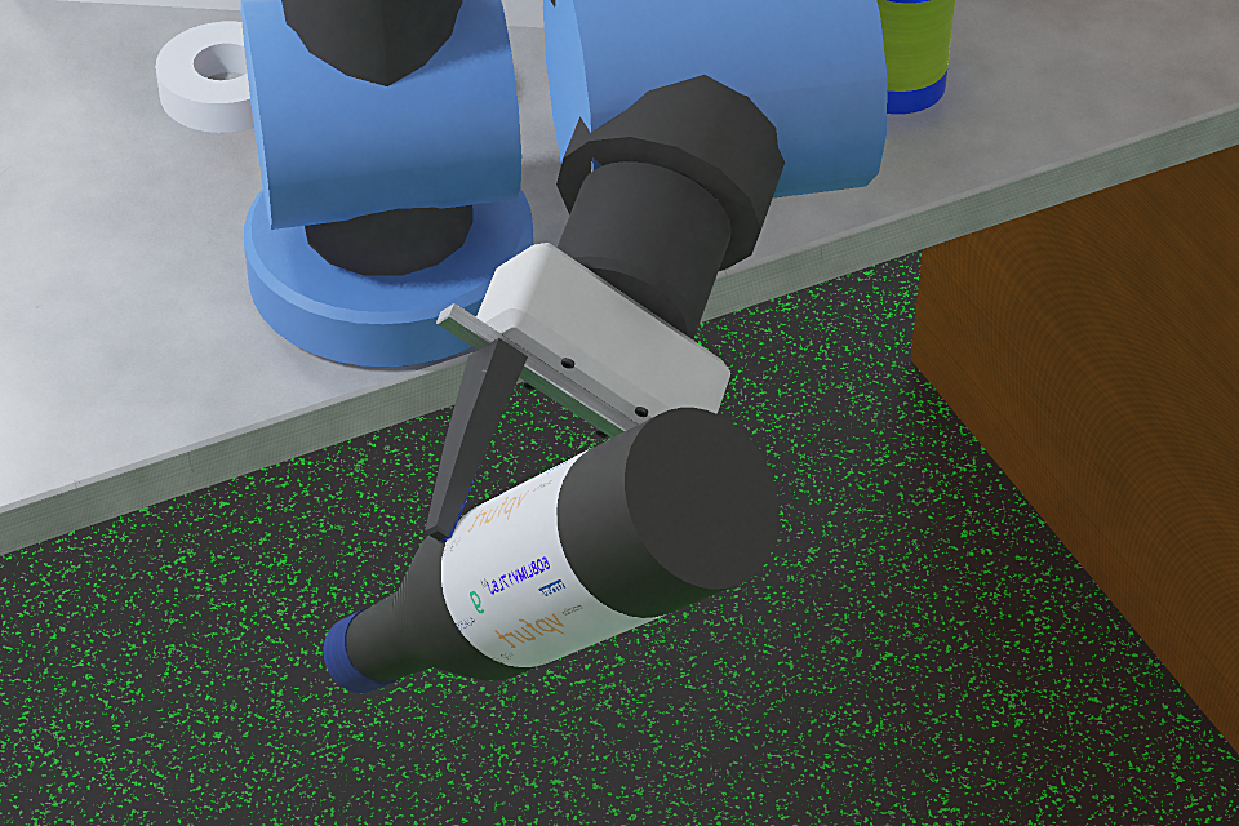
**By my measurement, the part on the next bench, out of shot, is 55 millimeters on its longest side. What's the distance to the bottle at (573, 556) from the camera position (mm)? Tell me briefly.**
Looks like 898 millimeters.

